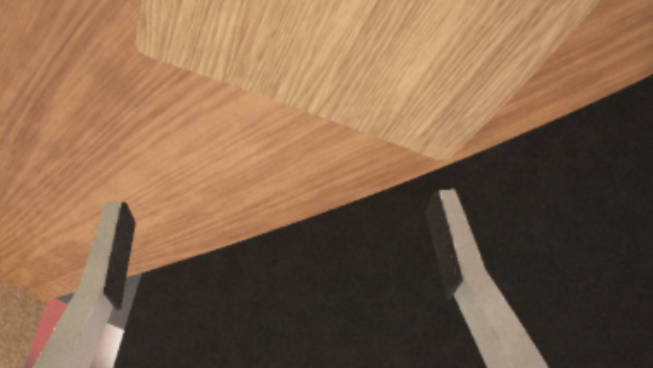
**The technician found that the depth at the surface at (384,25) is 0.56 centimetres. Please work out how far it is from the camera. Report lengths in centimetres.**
Roughly 32.1 centimetres. The 0.56 centimetres figure must have the wrong number or unit.

